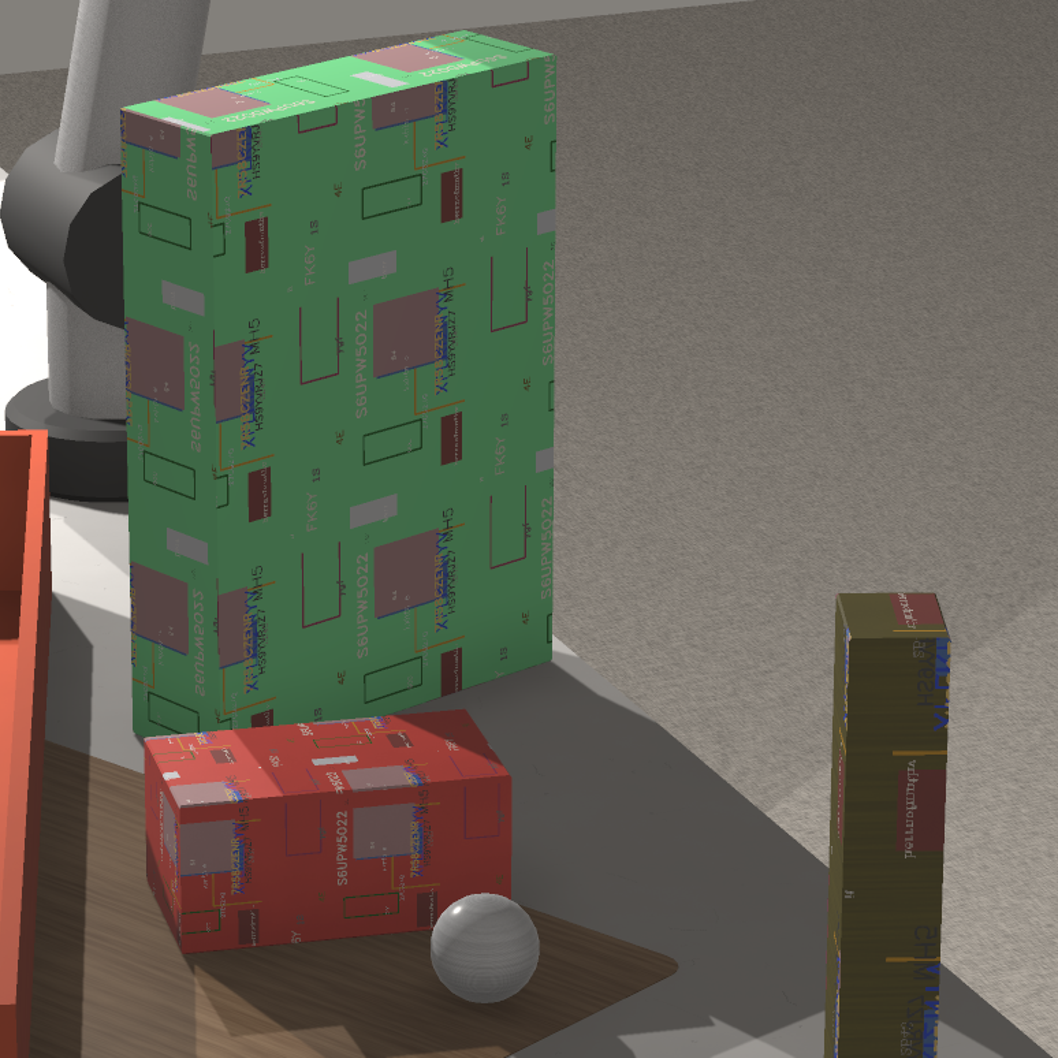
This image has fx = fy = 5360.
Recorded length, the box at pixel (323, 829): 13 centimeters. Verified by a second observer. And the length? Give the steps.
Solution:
Real span = 13.0 cm (given)
There's nothing to calculate: the length is 13.0 cm.
